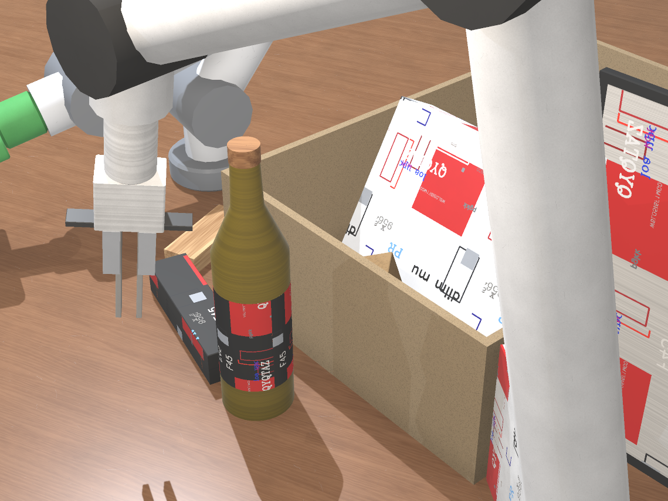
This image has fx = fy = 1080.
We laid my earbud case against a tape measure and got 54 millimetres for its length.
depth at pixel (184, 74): 1456 millimetres
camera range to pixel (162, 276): 1252 millimetres
